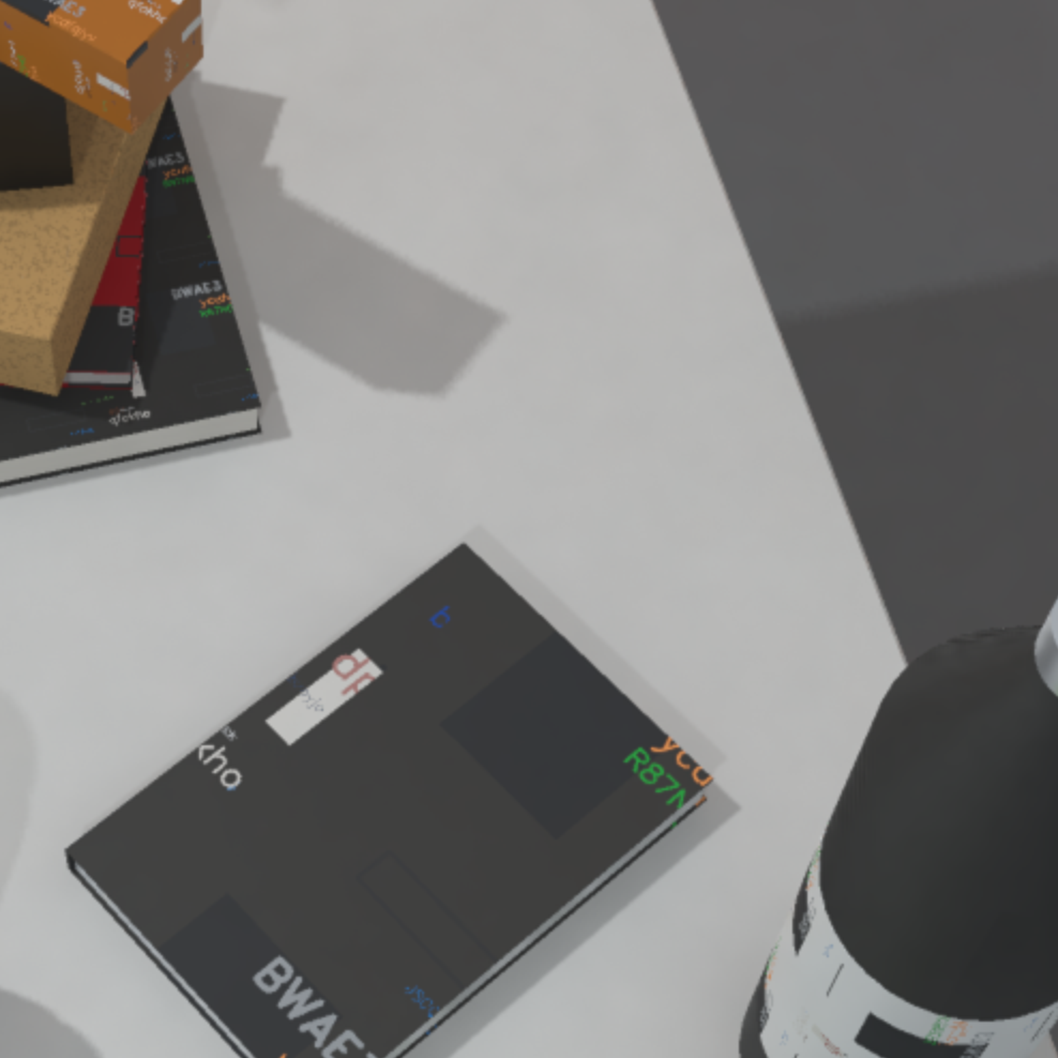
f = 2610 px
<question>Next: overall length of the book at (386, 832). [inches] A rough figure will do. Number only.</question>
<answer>8</answer>
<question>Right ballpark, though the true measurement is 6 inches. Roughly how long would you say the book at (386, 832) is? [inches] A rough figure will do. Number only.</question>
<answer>6</answer>
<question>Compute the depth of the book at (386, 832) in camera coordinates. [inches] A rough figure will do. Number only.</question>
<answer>28</answer>
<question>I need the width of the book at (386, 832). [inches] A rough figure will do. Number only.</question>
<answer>4</answer>
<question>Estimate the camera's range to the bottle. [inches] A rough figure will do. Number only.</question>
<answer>21</answer>
